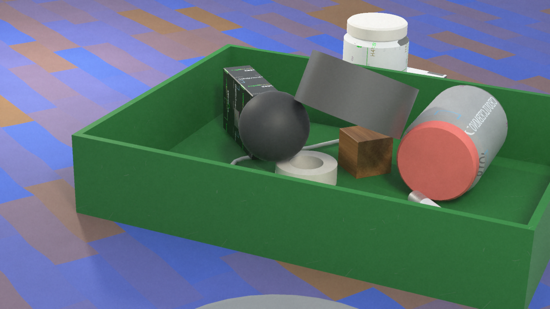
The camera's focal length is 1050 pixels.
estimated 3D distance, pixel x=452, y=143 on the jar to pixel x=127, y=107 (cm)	29.9
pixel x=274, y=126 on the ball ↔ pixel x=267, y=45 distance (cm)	47.9
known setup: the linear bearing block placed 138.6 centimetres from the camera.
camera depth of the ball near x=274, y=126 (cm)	94.8
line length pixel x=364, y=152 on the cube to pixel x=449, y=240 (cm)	22.6
